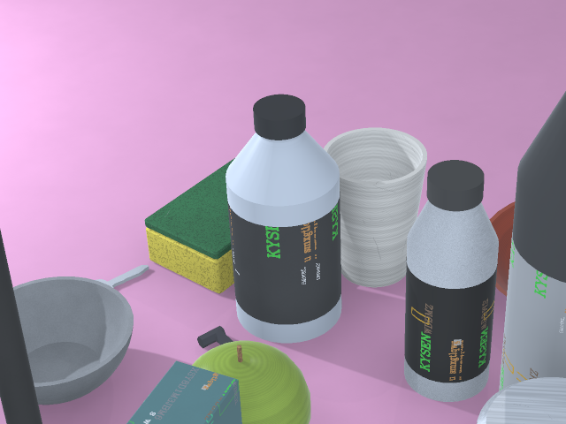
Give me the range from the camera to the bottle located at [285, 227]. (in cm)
70.3

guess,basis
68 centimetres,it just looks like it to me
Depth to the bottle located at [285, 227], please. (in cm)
70.3

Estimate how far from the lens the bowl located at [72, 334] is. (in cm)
75.8

